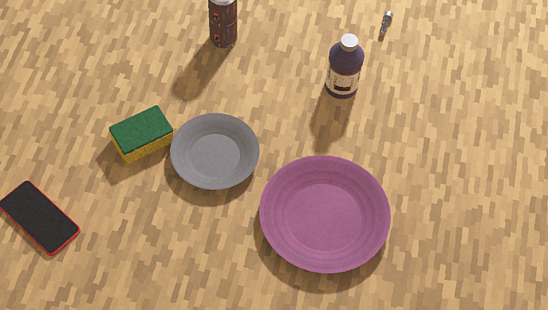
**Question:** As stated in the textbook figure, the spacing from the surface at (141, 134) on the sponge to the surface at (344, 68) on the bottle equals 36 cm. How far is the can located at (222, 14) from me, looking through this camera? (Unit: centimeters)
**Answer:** 148

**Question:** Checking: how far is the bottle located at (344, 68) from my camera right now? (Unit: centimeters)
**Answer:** 144

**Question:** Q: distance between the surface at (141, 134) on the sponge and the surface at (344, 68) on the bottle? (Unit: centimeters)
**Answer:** 36

